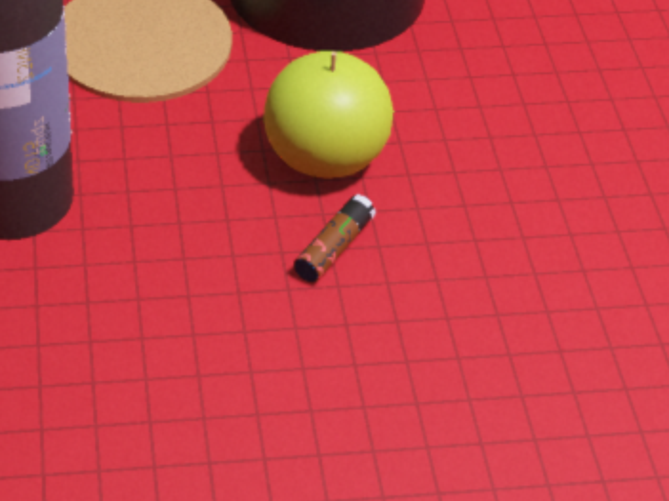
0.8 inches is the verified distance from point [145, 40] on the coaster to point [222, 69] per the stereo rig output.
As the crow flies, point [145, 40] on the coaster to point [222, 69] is 0.8 inches.
